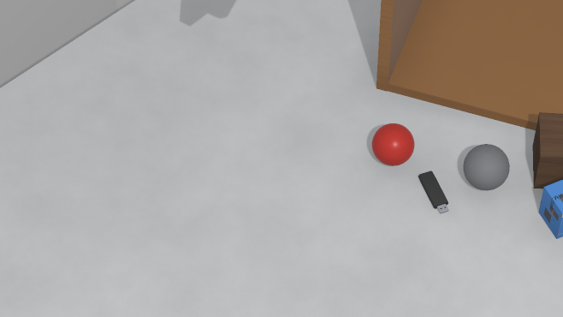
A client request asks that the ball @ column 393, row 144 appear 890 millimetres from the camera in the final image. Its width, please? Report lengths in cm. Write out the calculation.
Depth ≈ 119.8 cm
Edges: (372, 144), (414, 144)
Span in the image = 414 − 372 = 42 px
Focal length ≈ 1410 px
True span = depth × span in the image ÷ focal length = 119.8 × 42 ÷ 1410 = 3.6 cm
